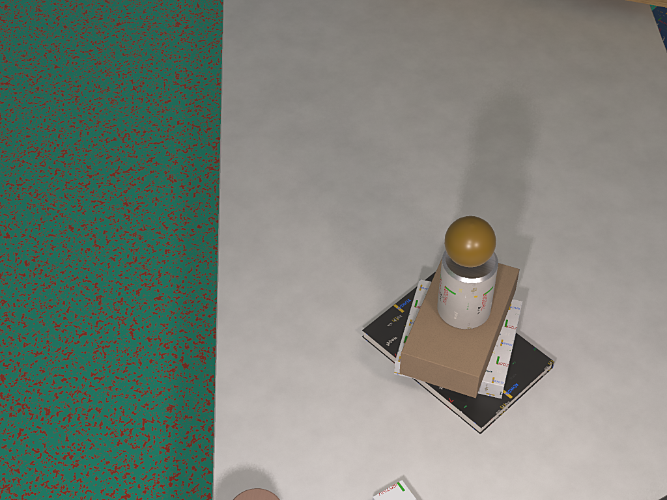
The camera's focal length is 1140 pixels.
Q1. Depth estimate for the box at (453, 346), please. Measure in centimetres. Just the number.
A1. 154

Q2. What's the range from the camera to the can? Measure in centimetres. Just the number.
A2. 149

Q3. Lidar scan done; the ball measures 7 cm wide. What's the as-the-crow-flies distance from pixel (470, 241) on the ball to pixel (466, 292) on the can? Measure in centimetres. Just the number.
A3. 9

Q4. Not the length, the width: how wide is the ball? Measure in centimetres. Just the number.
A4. 7

